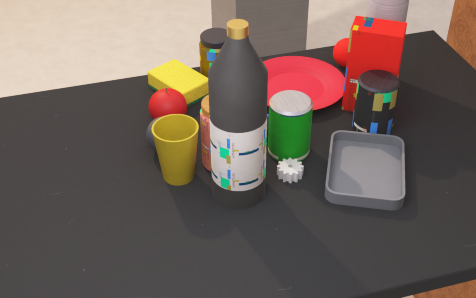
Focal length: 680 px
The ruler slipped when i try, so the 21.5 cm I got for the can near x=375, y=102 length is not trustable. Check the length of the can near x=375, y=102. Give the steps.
Distance ≈ 121.9 cm
Endpoints: (372, 133), (380, 70)
Apparent span = sqrt((380 - 372)^2 + (133 - 70)^2) = 64 px
Physical span = distance * apparent span / focal length = 121.9 * 64 / 680 = 11.5 cm
